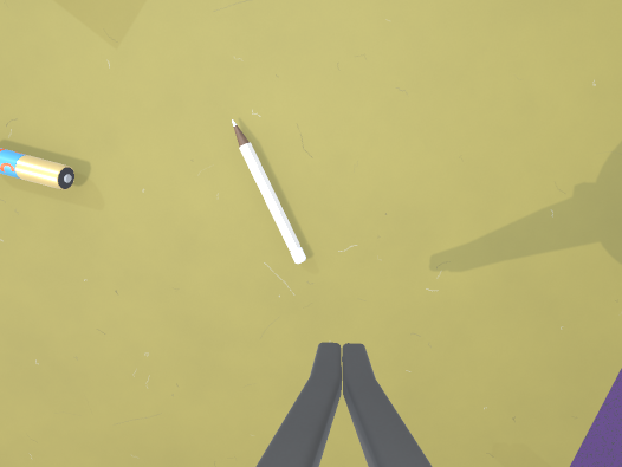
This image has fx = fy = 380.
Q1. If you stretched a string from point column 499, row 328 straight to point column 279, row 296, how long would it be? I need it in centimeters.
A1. Around 13.7 centimeters.

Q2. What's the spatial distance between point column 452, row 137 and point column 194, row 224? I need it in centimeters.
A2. I'd say 15.8 centimeters.

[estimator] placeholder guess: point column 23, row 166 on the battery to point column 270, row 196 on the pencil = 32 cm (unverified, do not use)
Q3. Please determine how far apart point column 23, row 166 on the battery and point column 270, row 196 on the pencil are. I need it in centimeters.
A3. Just about 13.7 centimeters.

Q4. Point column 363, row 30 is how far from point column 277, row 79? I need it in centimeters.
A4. They're about 5.4 centimeters apart.

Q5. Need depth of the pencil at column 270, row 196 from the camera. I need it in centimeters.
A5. Estimated at 21.9 centimeters.

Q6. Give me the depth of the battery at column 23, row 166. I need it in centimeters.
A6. 22 centimeters or so.

